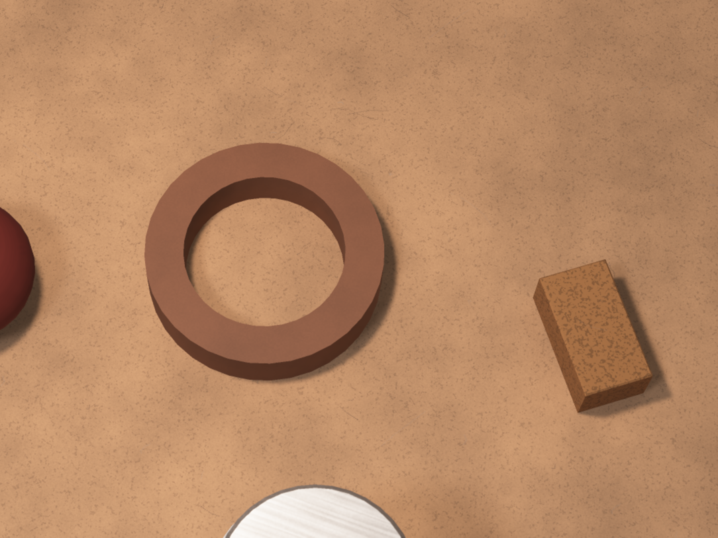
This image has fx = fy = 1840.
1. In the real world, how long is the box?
64 mm or so.
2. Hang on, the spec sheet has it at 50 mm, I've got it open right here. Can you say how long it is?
50 mm.
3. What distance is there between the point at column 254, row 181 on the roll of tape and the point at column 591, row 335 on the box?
It comes to 136 mm.
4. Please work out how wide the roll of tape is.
86 mm
